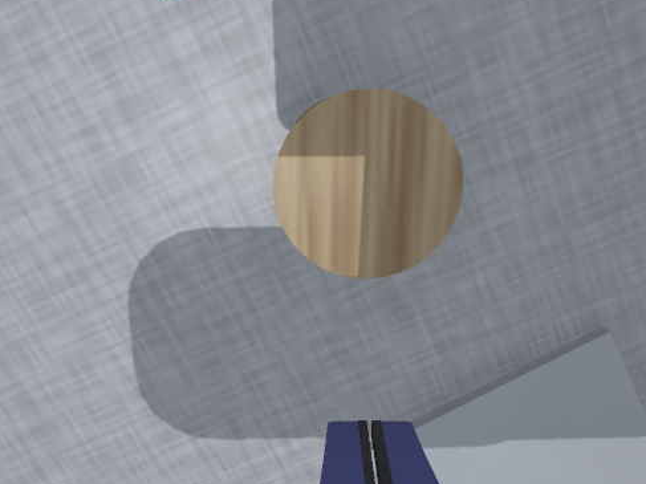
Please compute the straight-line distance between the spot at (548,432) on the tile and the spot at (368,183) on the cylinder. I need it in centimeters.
roughly 13.3 cm
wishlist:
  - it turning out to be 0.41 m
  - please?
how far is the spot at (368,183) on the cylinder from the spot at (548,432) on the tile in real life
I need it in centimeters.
roughly 13.3 cm
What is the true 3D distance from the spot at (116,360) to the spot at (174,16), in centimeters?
roughly 11.6 cm
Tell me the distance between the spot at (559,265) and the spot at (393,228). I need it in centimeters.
roughly 8.9 cm
